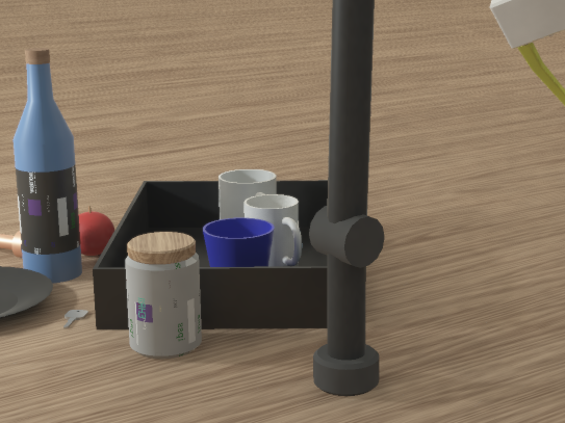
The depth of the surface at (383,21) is 430 centimeters.
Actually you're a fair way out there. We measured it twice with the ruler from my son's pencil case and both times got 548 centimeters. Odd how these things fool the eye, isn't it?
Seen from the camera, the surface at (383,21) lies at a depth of 548 centimeters.
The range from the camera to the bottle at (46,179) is 181 centimeters.
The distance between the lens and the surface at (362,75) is 133 centimeters.
